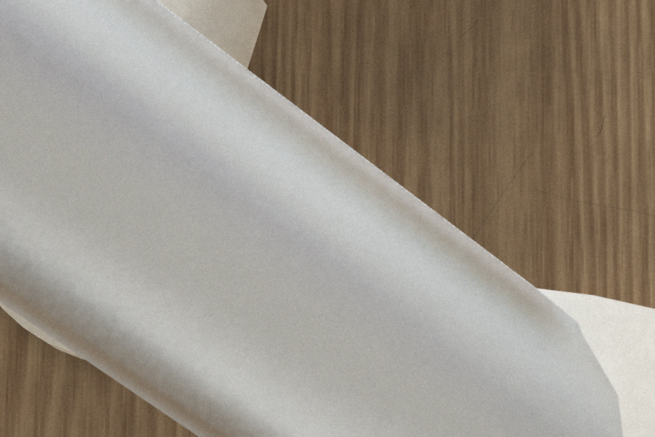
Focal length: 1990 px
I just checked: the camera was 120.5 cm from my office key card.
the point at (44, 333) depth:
71.6 cm
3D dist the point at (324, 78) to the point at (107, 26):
38.8 cm
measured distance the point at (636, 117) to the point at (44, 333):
23.9 cm
